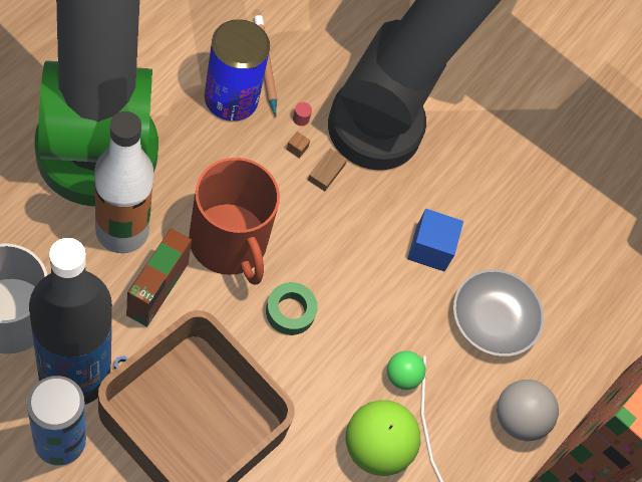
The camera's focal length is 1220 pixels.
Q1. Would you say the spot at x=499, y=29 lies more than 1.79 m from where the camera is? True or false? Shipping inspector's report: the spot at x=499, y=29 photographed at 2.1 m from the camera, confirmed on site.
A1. true

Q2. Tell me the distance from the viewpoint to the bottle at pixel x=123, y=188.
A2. about 1.64 m

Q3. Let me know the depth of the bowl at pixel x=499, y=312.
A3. about 1.86 m

